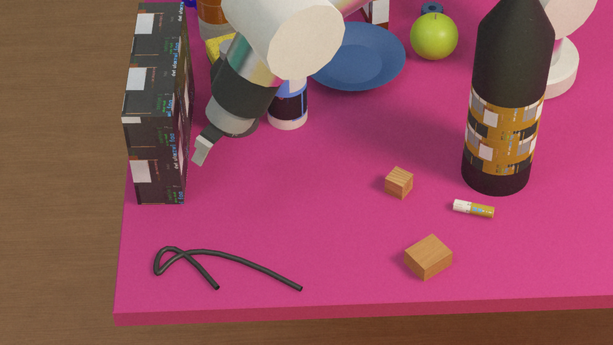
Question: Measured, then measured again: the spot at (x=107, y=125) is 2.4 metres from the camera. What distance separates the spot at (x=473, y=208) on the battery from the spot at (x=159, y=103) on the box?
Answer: 0.35 metres

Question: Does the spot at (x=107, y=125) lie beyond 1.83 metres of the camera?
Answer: Yes

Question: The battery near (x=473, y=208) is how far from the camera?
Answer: 1.22 metres

